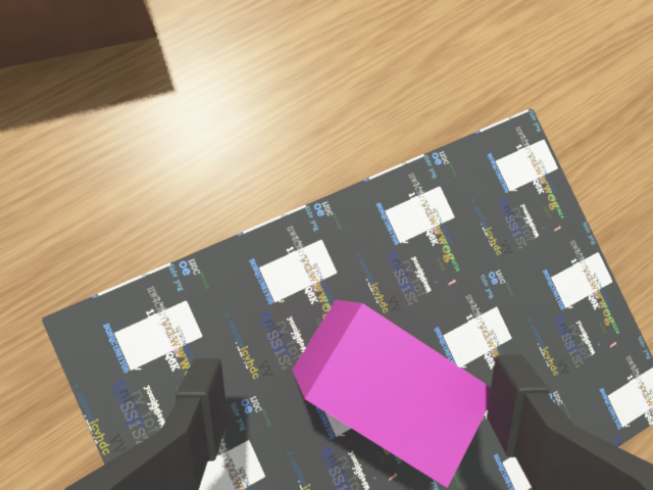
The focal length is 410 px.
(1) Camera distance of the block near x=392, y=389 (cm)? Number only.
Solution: 13.5
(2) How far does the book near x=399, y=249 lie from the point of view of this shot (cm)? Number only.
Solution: 19.2
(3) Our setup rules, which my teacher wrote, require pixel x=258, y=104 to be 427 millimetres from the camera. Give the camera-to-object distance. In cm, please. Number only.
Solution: 21
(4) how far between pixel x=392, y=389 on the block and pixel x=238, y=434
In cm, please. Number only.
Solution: 7.6
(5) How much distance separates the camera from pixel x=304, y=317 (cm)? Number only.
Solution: 18.1
